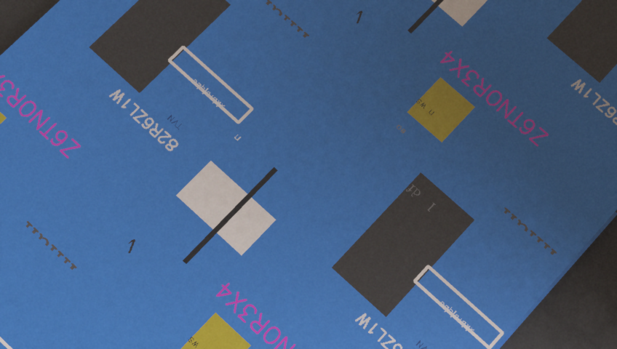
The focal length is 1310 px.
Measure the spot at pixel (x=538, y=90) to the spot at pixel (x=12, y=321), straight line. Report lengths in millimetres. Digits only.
158
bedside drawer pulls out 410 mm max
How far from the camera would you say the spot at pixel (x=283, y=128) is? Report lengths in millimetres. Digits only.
363
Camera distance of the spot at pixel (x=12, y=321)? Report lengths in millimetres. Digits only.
344
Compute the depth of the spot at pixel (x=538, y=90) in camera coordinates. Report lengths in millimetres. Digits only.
371
